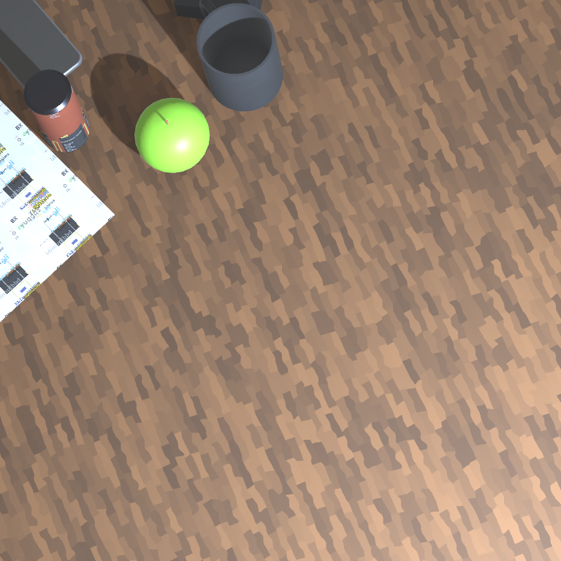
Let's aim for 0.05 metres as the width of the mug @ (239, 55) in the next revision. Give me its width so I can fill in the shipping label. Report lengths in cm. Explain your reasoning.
Distance from the camera ≈ 265.6 cm
Edge pixels: (201, 60), (276, 43)
Size in pixels = √((276 − 201)² + (60 − 43)²) = 77 px
Focal length ≈ 2350 px
Real size = distance from the camera × size in pixels ÷ focal length = 265.6 × 77 ÷ 2350 = 8.7 cm
